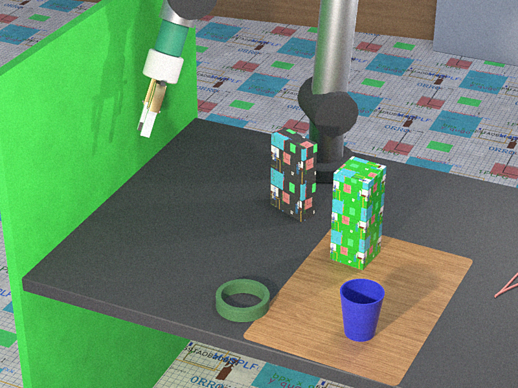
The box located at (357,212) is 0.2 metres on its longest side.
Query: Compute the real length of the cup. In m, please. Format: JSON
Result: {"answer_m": 0.1}
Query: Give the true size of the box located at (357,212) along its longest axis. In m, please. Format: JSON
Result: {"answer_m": 0.2}
